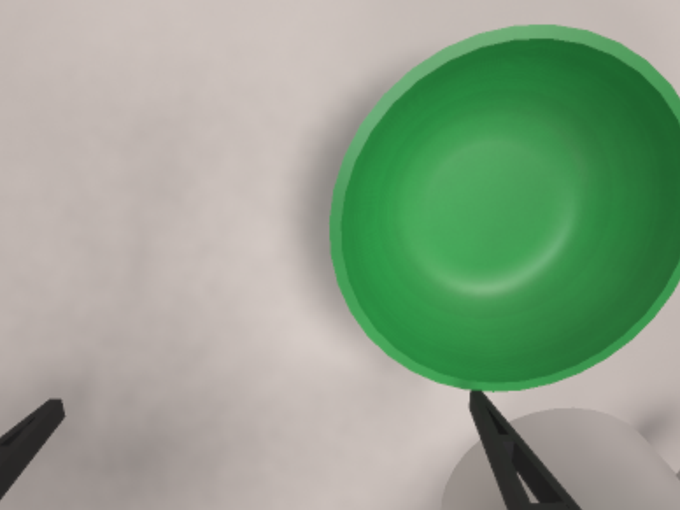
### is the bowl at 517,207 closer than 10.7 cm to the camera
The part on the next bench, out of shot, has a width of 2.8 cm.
No

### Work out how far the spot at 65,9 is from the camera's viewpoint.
The spot at 65,9 is at a depth of 12.3 cm.

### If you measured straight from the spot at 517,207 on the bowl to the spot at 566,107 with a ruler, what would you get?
The 3D distance between the spot at 517,207 on the bowl and the spot at 566,107 comes to 3.2 cm.

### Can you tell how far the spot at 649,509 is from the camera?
Seen from the camera, the spot at 649,509 lies at a depth of 13.3 cm.

